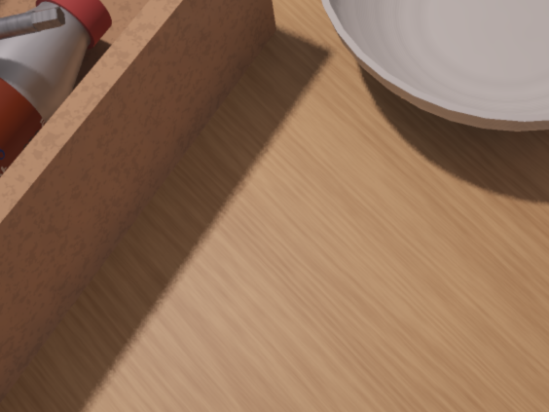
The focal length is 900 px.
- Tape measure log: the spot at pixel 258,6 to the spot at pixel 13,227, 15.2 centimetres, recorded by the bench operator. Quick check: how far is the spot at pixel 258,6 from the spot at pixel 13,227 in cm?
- 15.2 centimetres, as you mentioned.
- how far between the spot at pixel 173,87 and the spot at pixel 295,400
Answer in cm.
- Straight line: 13.2 centimetres.
